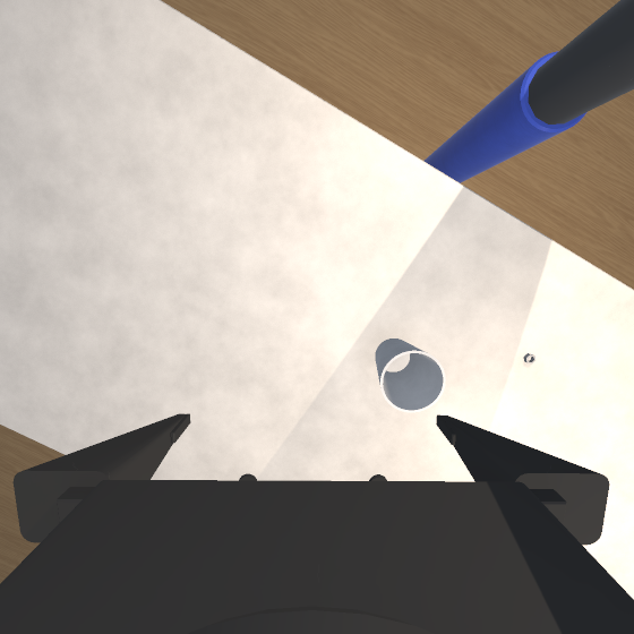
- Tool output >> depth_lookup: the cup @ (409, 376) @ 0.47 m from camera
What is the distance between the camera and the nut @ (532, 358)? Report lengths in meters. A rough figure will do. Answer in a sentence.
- Relative to the camera, the nut @ (532, 358) sits at a depth of 0.49 m.
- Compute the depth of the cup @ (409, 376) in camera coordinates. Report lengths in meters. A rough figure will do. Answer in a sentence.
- The z-distance from the camera to the cup @ (409, 376) is 0.47 m.
